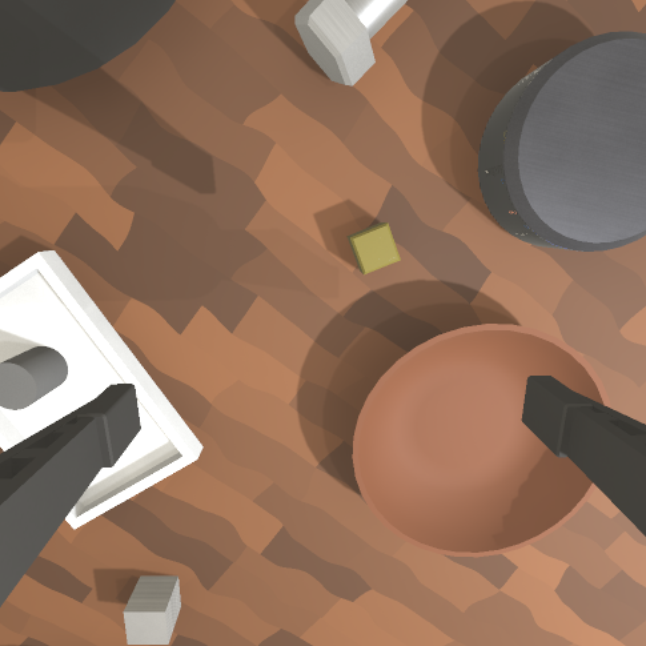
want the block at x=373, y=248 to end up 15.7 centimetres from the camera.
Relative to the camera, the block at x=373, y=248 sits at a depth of 18.8 centimetres.
